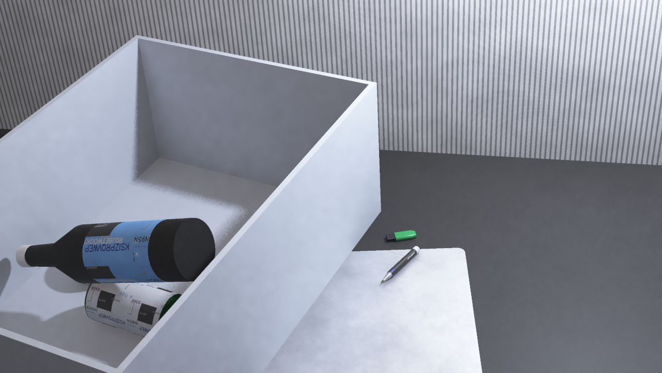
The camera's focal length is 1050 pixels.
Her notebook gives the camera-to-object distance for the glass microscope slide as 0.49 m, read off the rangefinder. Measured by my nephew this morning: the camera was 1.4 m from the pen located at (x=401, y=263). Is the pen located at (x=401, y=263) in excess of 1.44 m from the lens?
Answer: no
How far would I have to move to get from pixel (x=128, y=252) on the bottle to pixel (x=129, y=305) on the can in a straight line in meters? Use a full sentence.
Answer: The 3D distance between pixel (x=128, y=252) on the bottle and pixel (x=129, y=305) on the can comes to 0.1 m.
